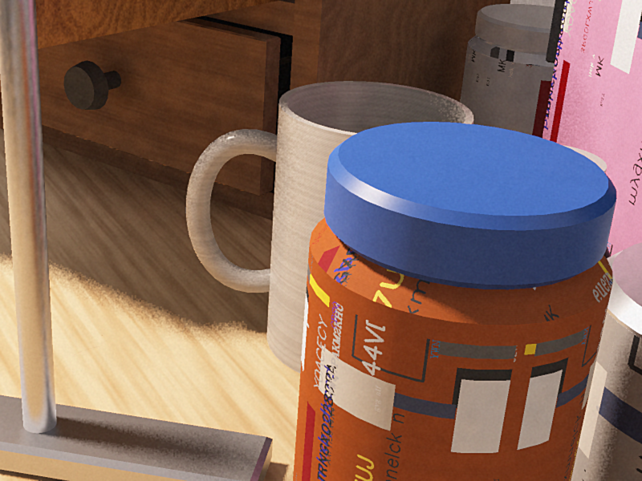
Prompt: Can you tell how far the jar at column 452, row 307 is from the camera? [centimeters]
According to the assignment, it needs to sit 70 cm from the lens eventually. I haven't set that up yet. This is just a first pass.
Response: 18.4

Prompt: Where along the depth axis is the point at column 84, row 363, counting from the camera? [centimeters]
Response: 40.6

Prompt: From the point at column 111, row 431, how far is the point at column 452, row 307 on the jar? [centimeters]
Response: 19.6

